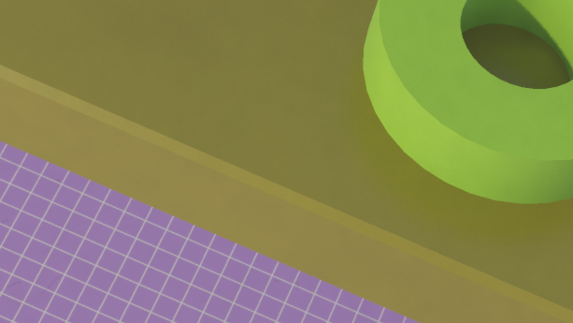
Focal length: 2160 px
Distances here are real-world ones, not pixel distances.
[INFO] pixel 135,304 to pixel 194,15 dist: 95.6 cm
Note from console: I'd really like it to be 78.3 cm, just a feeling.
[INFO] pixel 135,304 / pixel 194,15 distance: 95.6 cm
